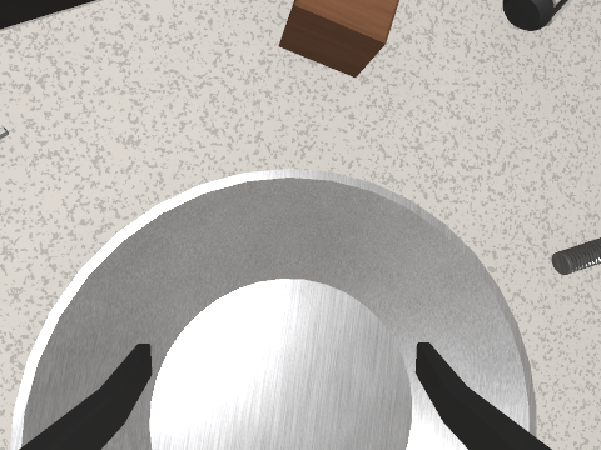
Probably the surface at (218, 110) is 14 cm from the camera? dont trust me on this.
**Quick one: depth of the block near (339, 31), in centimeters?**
16.5

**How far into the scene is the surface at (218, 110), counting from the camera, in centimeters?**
18.2

